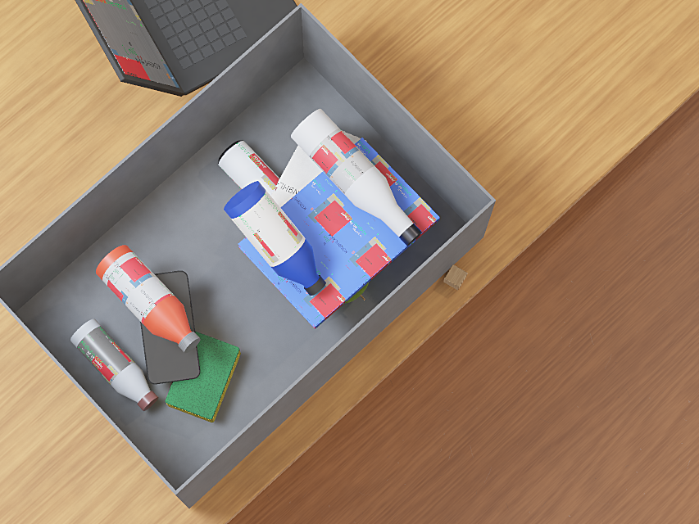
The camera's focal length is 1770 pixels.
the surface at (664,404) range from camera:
3.23 m
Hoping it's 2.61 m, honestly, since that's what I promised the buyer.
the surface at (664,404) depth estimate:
3.23 m
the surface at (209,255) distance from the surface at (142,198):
0.13 m
